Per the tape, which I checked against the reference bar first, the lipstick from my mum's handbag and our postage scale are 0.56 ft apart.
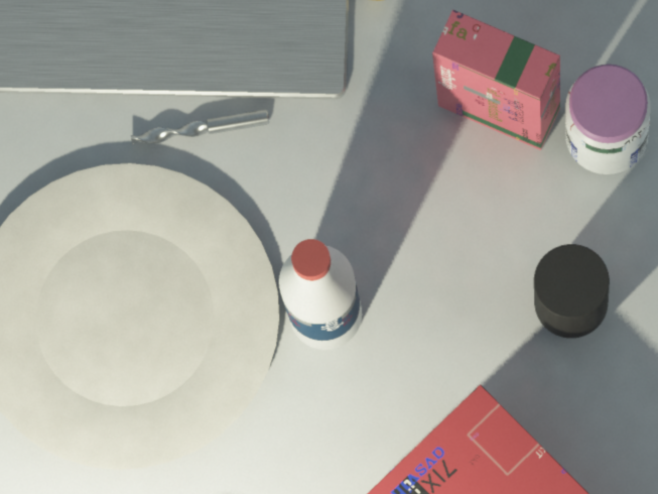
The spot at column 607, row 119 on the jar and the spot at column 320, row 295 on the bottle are 1 ft apart.
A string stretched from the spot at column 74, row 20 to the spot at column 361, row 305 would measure 1 ft.
